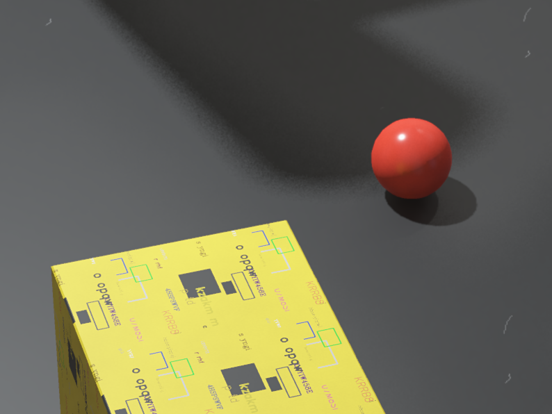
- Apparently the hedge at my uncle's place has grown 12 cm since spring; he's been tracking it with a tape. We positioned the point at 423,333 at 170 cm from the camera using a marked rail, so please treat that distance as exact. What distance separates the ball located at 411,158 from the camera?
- ~177.4 cm
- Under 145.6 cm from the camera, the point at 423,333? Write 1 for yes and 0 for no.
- 0
